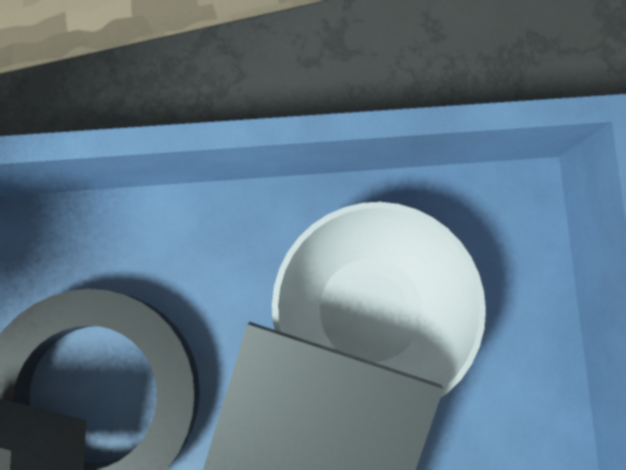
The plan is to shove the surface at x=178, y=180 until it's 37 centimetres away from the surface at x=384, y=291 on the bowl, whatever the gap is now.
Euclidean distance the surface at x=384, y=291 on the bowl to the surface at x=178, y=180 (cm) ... 13.5
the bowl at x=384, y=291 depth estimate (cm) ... 40.9
